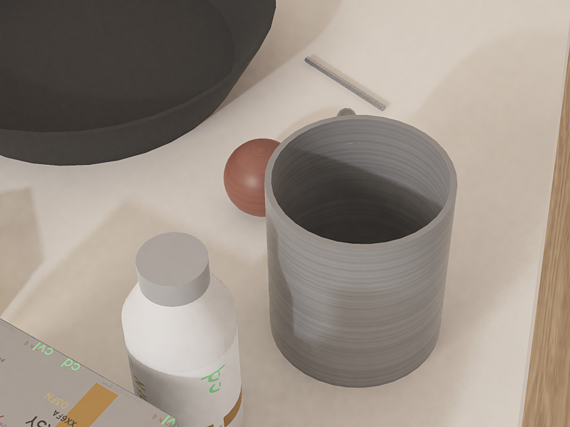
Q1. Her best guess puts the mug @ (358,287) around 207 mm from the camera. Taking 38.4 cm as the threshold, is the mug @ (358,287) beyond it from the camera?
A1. yes

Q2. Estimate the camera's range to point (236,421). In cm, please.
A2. 56.4 cm

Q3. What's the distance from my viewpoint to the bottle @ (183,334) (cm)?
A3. 50.3 cm

